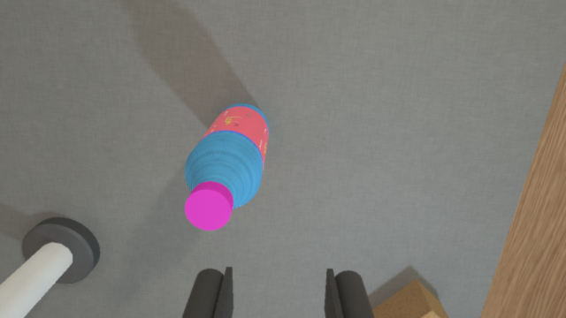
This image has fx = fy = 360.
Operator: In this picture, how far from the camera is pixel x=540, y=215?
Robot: 135.9 cm.
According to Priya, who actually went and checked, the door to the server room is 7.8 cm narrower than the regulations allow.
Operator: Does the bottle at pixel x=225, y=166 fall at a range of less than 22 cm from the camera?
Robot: No.
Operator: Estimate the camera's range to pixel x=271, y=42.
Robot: 38.4 cm.
